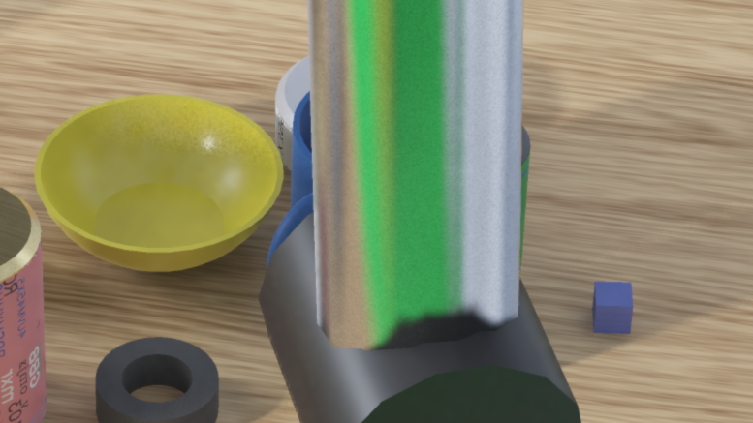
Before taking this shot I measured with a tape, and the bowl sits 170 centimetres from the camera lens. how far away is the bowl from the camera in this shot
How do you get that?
Depth = 170.0 cm (your figure)
No estimate is needed, so the answer is 170.0 cm.
